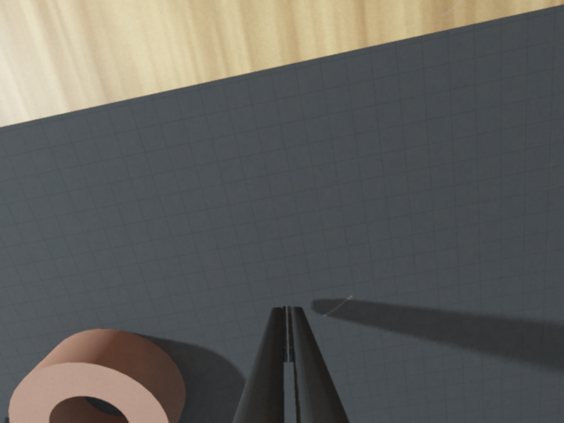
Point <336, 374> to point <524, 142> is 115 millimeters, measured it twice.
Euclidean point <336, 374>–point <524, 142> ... 115 millimeters
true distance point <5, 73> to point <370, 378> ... 180 millimeters
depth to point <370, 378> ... 138 millimeters
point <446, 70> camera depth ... 103 millimeters
